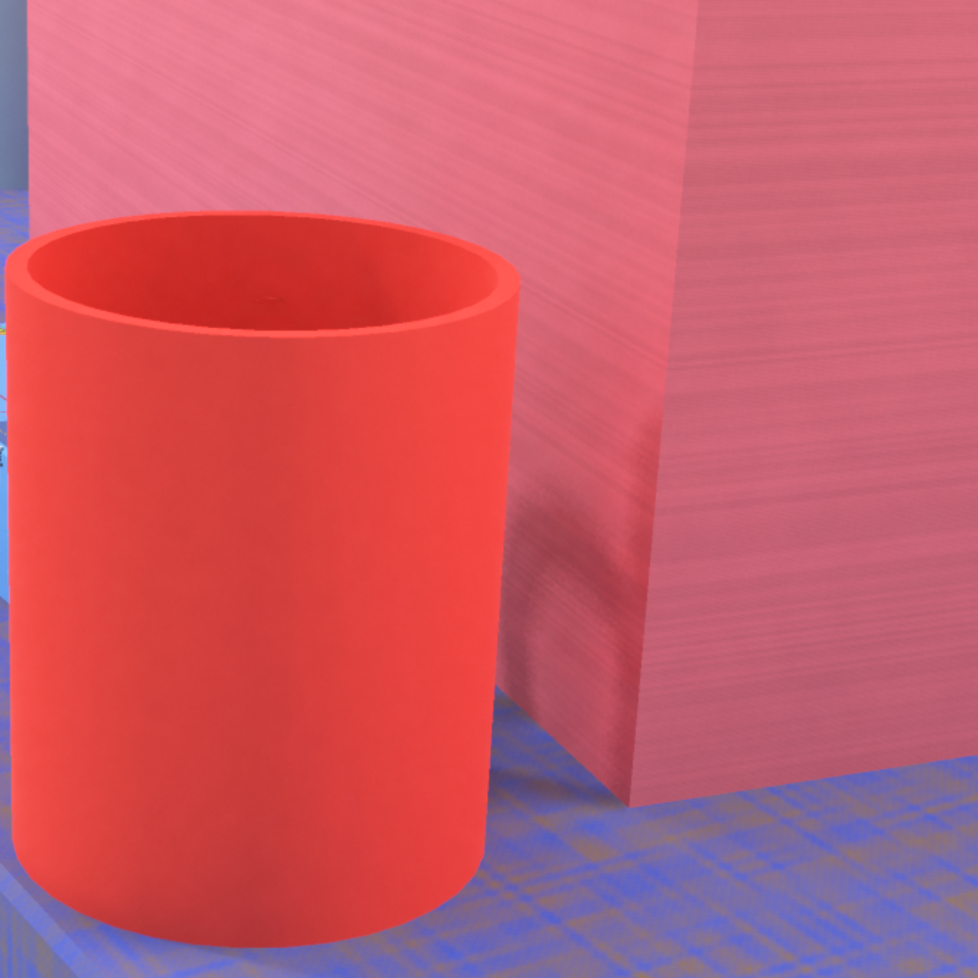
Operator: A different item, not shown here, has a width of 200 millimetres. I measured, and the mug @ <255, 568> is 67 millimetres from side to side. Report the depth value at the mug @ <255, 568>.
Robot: About 304 millimetres
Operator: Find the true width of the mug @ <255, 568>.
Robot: 67 millimetres
